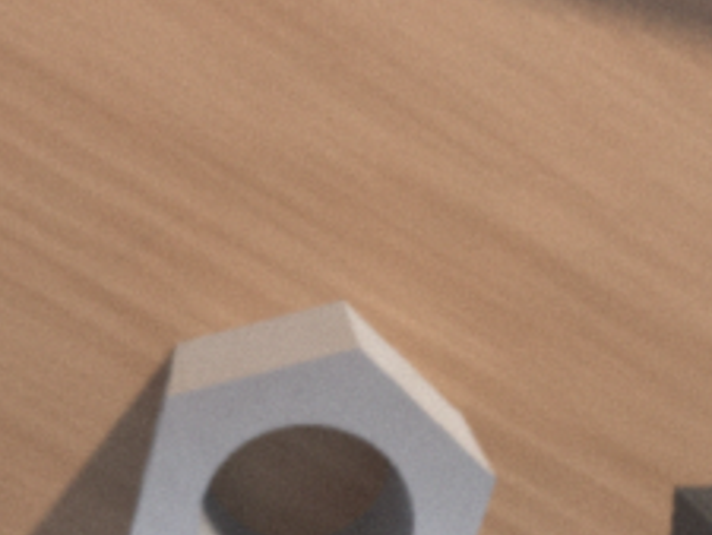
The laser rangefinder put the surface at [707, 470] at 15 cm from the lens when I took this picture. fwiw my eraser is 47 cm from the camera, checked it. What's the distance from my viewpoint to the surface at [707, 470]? 15 cm
